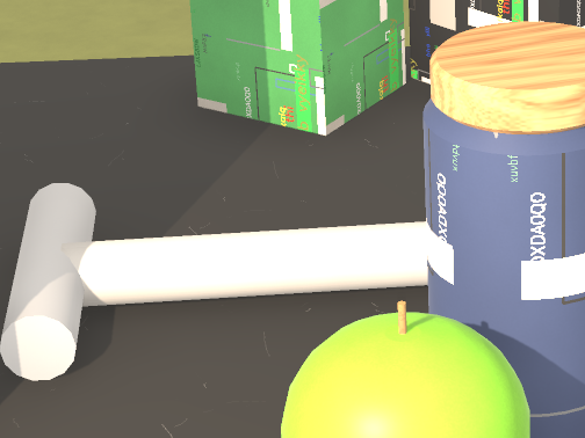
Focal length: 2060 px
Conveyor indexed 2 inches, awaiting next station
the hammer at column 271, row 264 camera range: 30.6 inches
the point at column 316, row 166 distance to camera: 35.4 inches
